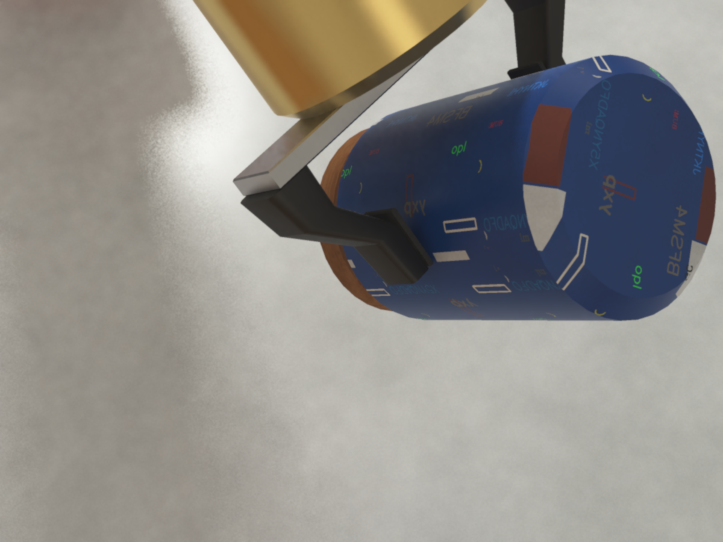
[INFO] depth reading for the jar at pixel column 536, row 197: 277 millimeters
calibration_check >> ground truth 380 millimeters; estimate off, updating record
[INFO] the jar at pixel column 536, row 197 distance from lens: 380 millimeters
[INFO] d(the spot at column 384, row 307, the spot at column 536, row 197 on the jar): 152 millimeters
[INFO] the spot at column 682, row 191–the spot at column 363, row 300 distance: 165 millimeters
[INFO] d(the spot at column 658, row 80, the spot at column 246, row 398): 388 millimeters
